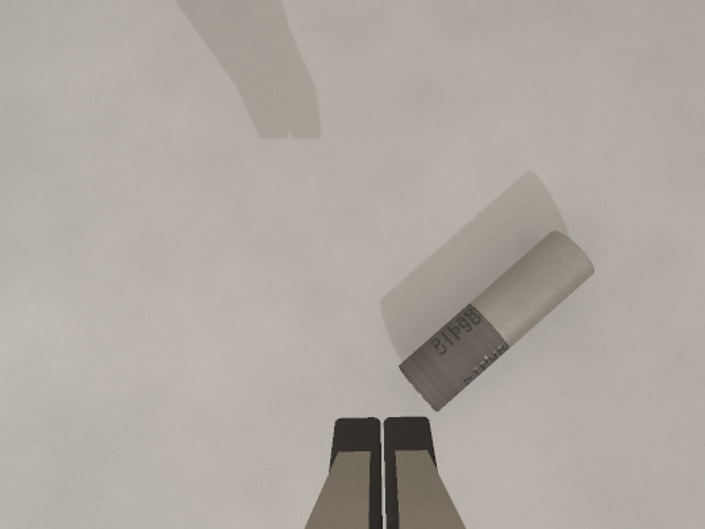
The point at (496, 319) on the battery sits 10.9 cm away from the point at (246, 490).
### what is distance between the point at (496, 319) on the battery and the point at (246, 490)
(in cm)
10.9 centimeters

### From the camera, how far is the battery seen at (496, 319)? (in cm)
about 18.7 centimeters

